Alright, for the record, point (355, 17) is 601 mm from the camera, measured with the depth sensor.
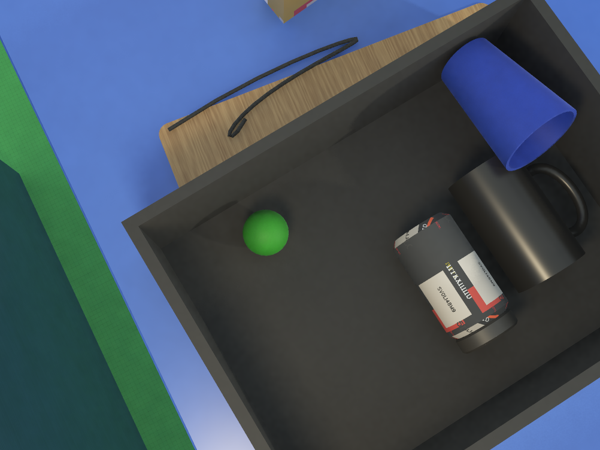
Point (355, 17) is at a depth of 601 mm.
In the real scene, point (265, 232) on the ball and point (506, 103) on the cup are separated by 182 mm, point to point.
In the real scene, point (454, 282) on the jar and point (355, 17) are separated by 230 mm, point to point.
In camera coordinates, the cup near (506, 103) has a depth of 490 mm.
